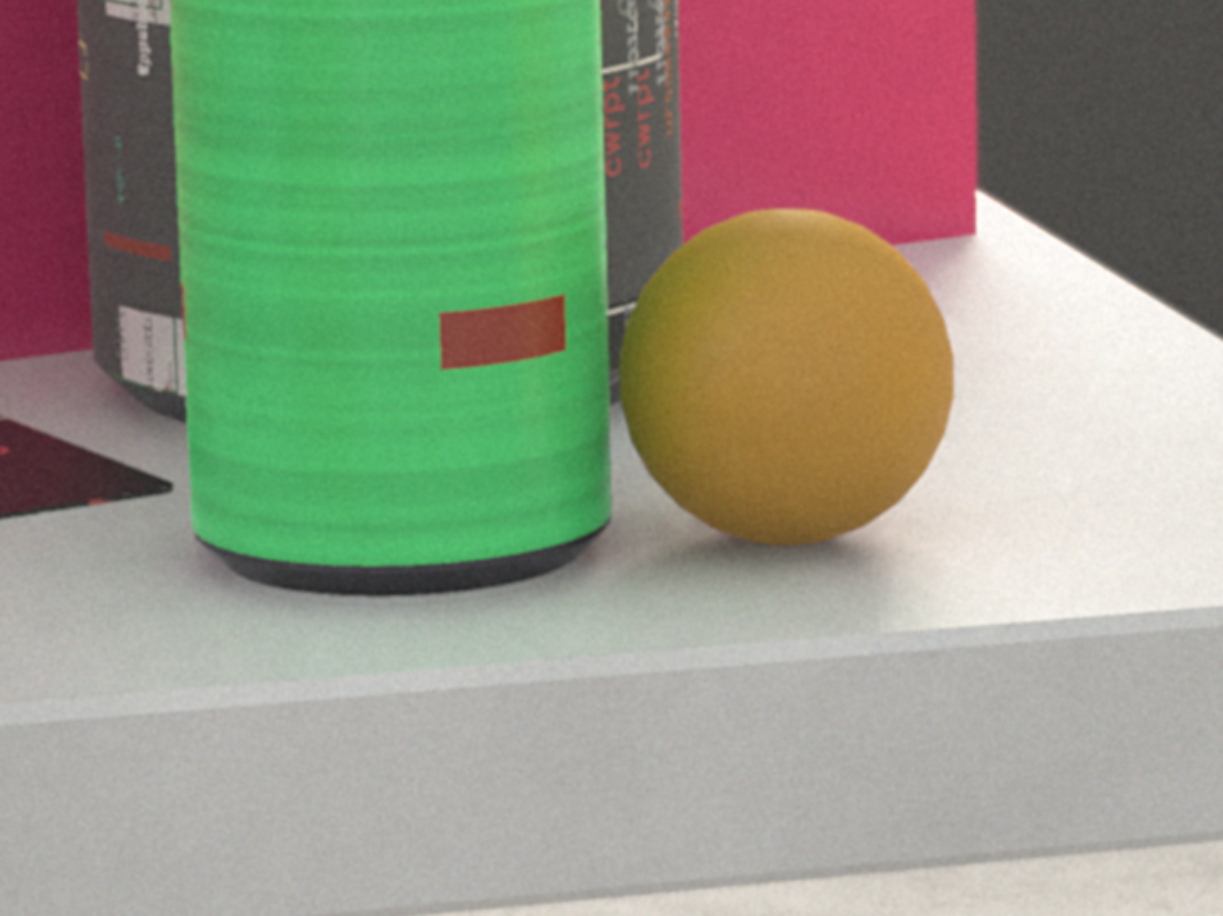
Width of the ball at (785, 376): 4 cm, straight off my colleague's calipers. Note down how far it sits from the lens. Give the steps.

Physical span = 4.0 cm (your figure)
Opposite edges: (619, 384), (953, 370)
Span in the image = sqrt((953 - 619)**2 + (384 - 370)**2) = 334 px
Focal length ~ 5360 px
Depth = focal length * physical span / span in the image = 5360 * 4.0 / 334 = 64.2 cm
